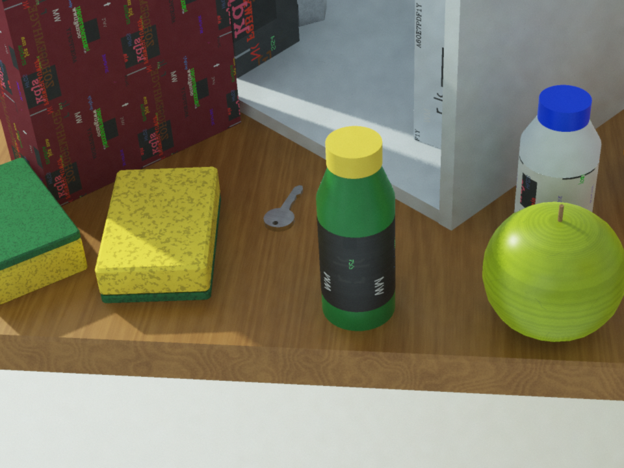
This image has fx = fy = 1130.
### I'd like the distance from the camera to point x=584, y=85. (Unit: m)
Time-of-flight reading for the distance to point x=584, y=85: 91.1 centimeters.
0.911

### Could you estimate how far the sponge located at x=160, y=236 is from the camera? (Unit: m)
0.823

